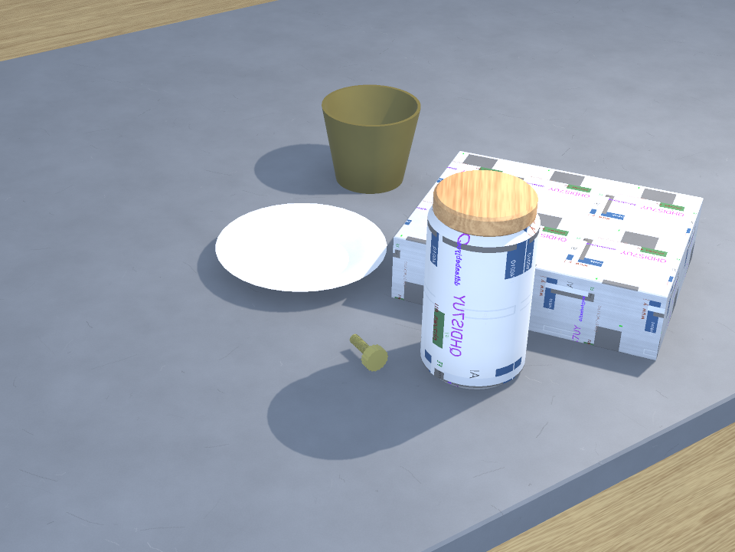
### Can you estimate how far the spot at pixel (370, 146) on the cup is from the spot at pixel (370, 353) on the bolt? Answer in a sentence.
The vector from the spot at pixel (370, 353) on the bolt to the spot at pixel (370, 146) on the cup has a length of 269 millimeters.

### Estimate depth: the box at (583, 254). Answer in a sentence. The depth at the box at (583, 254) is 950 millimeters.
The range from the camera to the box at (583, 254) is 950 millimeters.

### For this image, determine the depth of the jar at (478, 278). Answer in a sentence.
Seen from the camera, the jar at (478, 278) lies at a depth of 841 millimeters.

